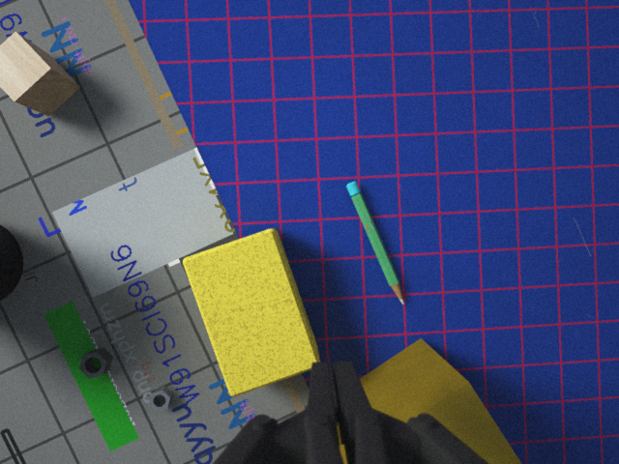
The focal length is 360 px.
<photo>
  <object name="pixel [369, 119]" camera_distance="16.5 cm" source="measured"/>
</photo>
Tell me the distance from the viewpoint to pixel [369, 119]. 16.5 cm
